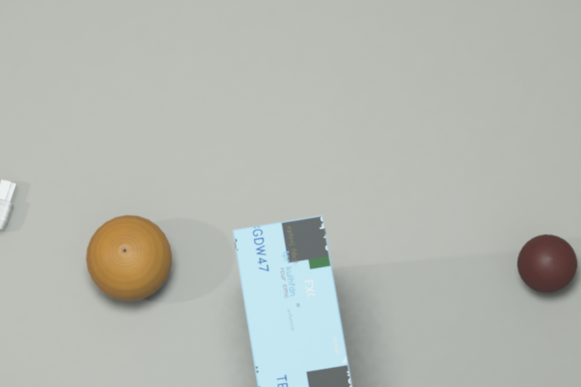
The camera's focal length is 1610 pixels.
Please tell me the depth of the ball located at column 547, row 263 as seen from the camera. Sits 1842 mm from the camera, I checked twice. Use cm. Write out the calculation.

Distance ~ 184.2 cm (as stated)
No estimate is needed, so the answer is 184.2 cm.
